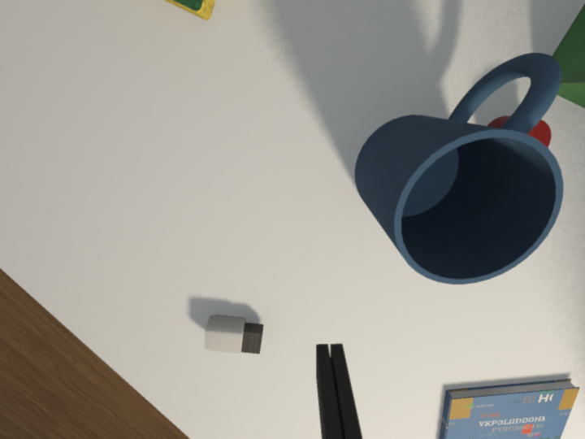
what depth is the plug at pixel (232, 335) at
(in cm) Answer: approximately 23.1 cm
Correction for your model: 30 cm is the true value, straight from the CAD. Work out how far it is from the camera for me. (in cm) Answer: 30 cm
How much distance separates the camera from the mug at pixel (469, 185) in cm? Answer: approximately 24.2 cm
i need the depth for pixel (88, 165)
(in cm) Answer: approximately 25.6 cm
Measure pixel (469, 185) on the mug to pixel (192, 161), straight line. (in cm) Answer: approximately 22.9 cm
